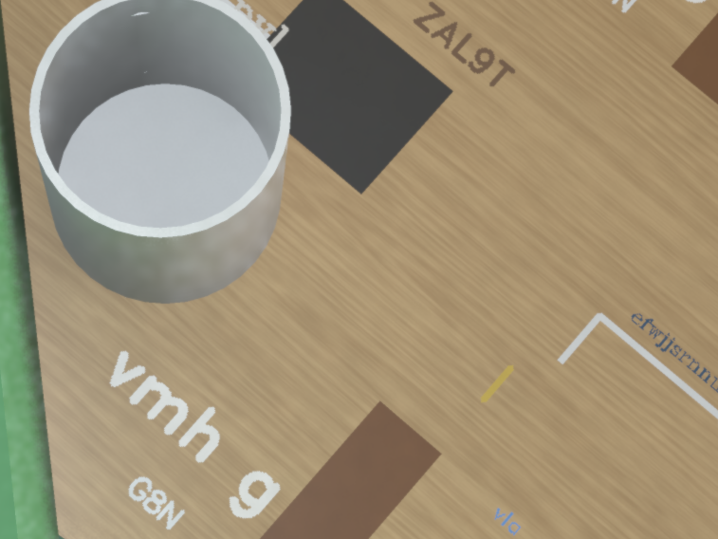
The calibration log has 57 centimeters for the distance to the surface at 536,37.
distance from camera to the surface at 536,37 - 57 centimeters
